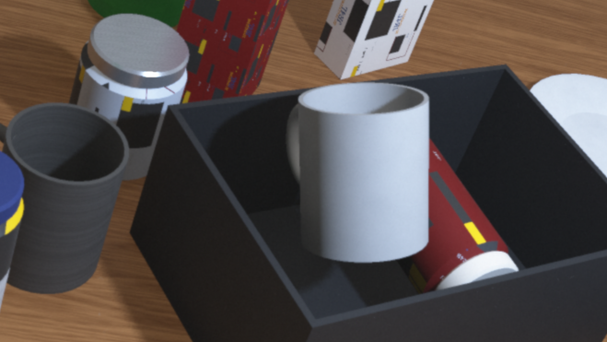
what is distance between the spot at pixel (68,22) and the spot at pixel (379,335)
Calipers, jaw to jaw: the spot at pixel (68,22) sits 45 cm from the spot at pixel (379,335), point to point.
45 cm.
